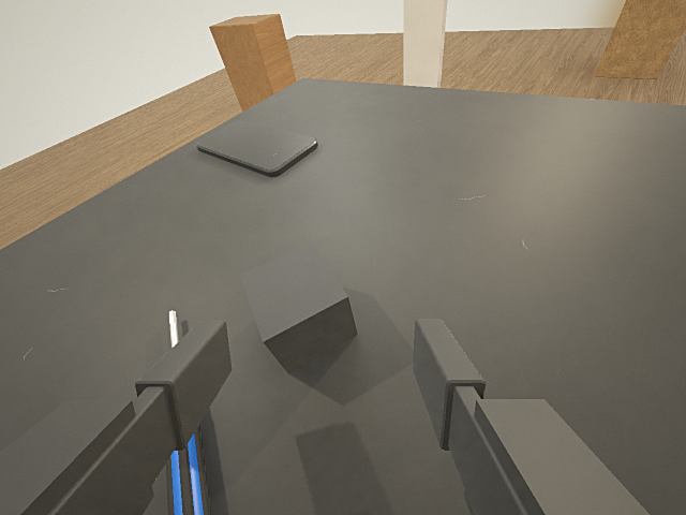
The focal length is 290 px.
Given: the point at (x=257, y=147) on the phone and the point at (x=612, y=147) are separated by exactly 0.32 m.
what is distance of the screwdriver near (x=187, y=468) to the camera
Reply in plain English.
The camera sees the screwdriver near (x=187, y=468) at a depth of 0.116 m.

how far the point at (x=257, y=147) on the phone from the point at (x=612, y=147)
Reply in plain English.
The Euclidean distance from the point at (x=257, y=147) on the phone to the point at (x=612, y=147) measures 0.32 m.

